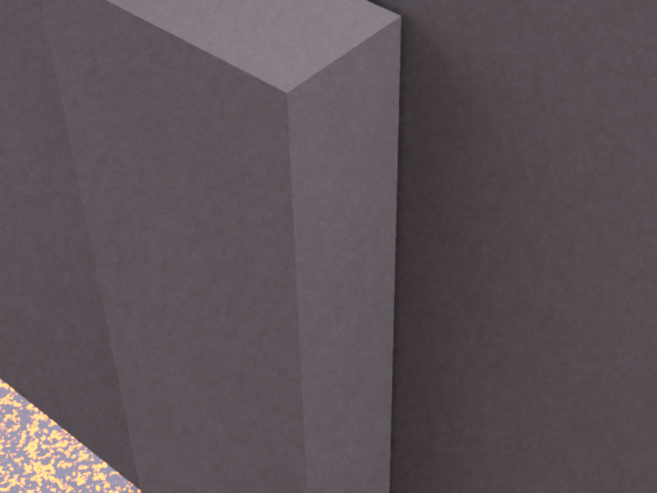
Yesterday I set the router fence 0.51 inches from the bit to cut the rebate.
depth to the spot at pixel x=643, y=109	6.5 inches
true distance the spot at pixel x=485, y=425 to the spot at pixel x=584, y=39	3.5 inches
